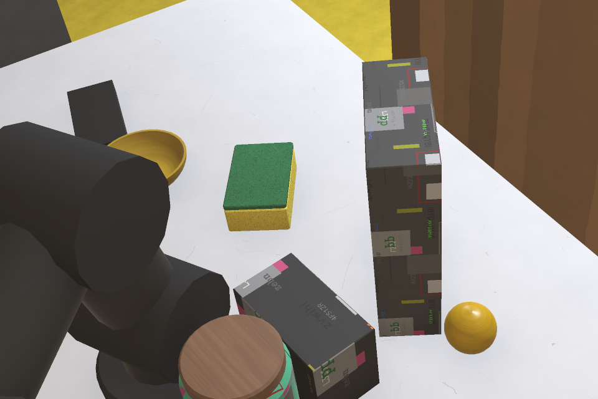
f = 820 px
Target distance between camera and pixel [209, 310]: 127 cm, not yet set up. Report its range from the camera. 70 cm
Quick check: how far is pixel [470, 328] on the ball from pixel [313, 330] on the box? 14.3 cm
